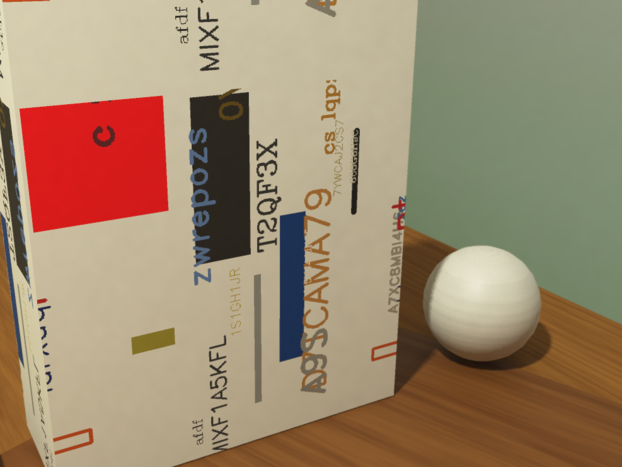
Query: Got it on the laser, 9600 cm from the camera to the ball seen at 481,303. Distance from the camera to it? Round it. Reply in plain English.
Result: Roughly 37 cm. The 9600 cm figure must have the wrong number or unit.
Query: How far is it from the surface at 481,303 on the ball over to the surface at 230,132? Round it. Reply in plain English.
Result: I'd say 15 cm.
